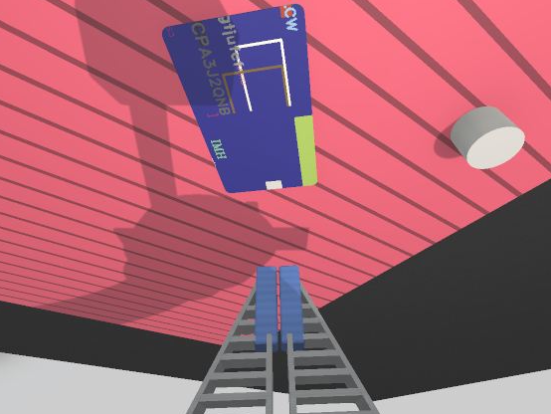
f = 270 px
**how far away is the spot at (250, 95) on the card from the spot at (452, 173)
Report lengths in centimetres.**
11.5

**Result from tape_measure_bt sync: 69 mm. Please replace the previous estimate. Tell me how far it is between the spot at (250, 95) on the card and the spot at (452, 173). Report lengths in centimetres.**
6.9

